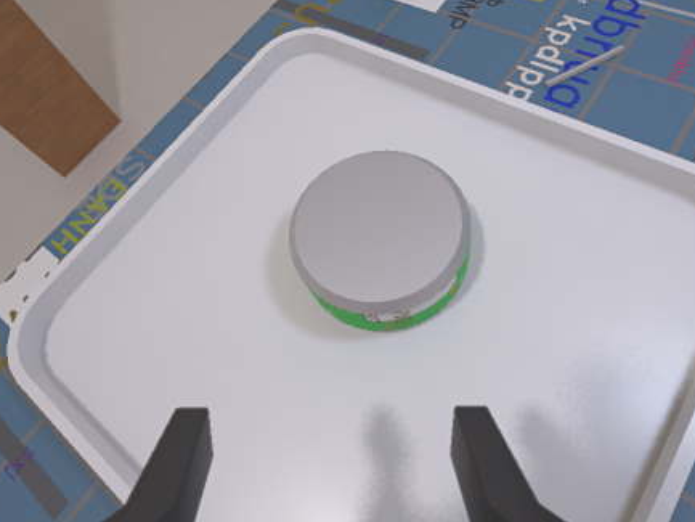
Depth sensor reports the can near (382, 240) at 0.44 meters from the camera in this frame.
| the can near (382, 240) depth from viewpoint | 0.44 meters. |
